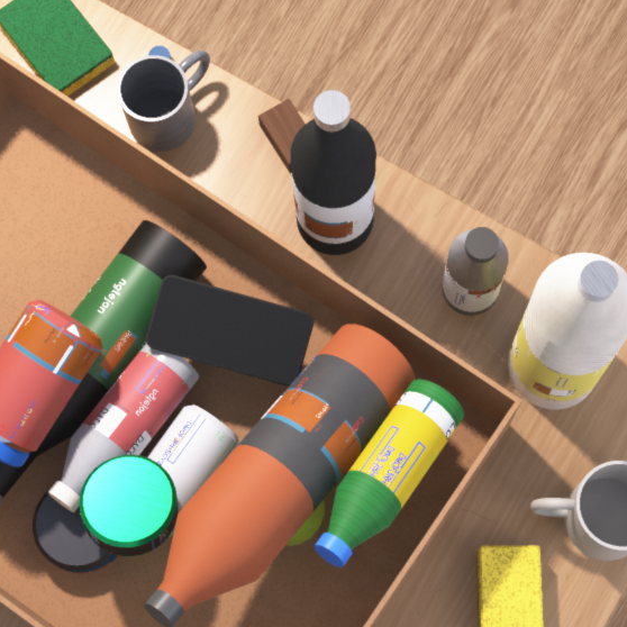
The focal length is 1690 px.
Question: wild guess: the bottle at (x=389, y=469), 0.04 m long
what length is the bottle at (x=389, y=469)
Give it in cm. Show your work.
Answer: Distance ≈ 145.3 cm
Edge pixels: (326, 560), (444, 389)
Apparent size = √((444 − 326)² + (560 − 389)²) = 208 px
Real size = distance × apparent size / focal length = 145.3 × 208 / 1690 = 17.9 cm
